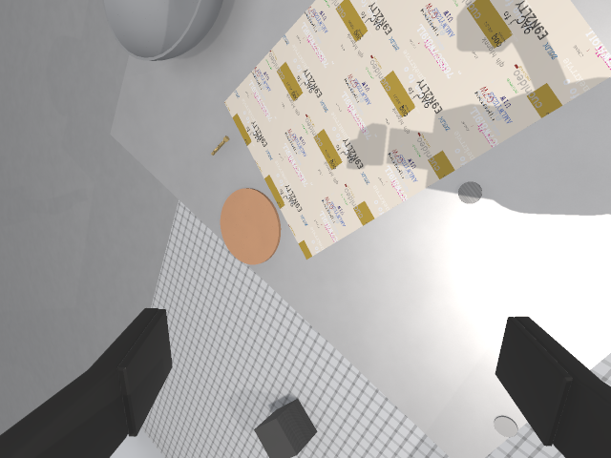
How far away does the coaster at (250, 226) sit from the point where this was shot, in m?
Roughly 0.439 m.
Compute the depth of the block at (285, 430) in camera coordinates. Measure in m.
Roughly 0.406 m.
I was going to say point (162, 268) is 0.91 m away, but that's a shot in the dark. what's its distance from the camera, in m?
Roughly 0.55 m.
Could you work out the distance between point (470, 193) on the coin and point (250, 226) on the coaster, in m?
Roughly 0.242 m.
